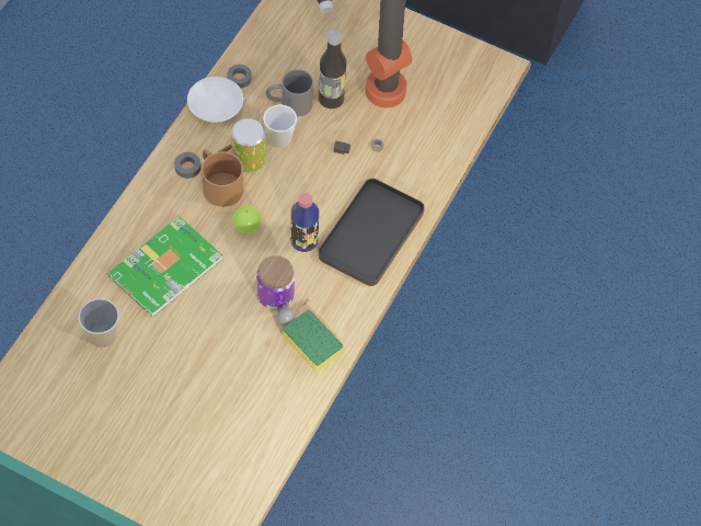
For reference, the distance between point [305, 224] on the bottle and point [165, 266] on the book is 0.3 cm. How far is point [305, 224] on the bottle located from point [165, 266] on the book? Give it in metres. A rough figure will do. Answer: I think there's been a mix-up: it looks like 0.3 m, not 0.3 cm.
